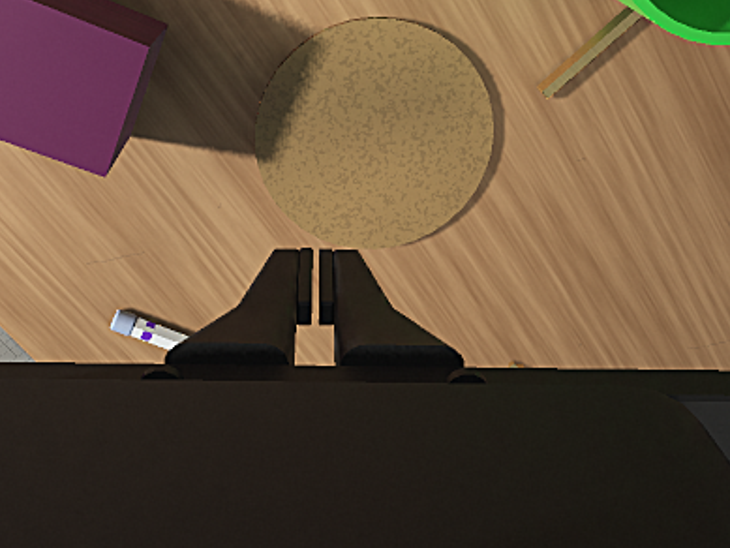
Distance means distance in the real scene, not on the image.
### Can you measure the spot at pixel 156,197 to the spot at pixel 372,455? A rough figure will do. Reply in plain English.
From the spot at pixel 156,197 to the spot at pixel 372,455 it is 26 centimetres.

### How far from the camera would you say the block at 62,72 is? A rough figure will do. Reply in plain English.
Seen from the camera, the block at 62,72 lies at a depth of 23 centimetres.

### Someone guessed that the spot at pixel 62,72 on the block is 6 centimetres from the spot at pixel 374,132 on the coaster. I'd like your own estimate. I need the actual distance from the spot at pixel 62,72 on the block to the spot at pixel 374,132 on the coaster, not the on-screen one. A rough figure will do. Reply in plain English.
Measured point to point, the spot at pixel 62,72 on the block and the spot at pixel 374,132 on the coaster are 12 centimetres apart.

